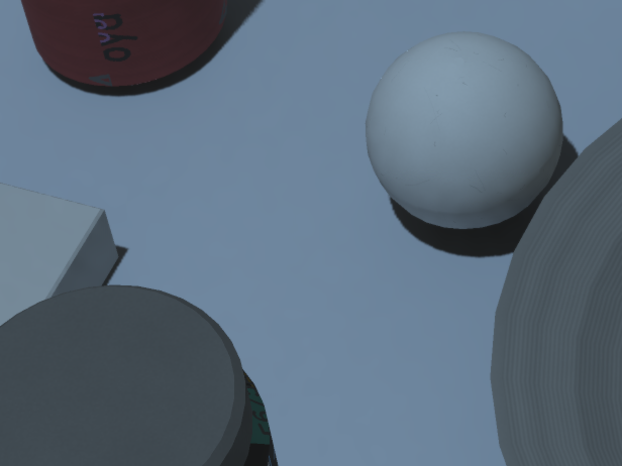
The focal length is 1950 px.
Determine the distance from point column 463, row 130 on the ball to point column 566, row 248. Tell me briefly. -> 1.8 in or so.
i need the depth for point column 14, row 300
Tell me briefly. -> Roughly 21.5 in from the viewpoint.
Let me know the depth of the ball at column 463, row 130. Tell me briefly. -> Roughly 21 in from the viewpoint.
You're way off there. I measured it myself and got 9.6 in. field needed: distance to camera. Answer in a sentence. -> It's 9.6 in away.
